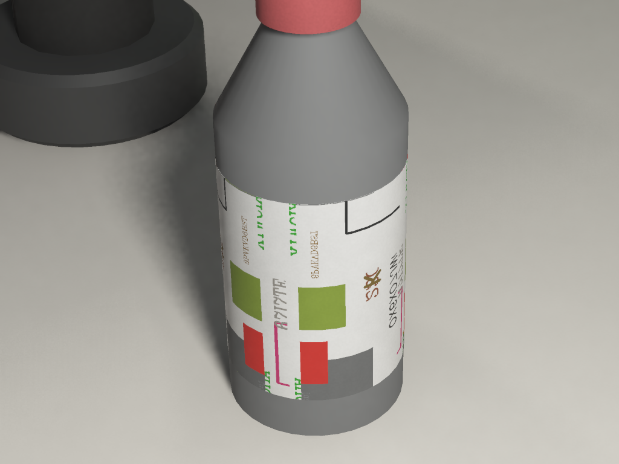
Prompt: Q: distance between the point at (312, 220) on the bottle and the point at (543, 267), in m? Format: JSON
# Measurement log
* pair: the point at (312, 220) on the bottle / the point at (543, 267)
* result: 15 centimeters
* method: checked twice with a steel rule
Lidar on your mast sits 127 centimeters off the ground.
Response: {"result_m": 0.15}

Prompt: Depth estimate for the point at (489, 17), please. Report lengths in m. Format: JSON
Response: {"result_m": 0.707}

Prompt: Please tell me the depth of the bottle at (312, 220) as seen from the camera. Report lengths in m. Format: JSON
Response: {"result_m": 0.404}

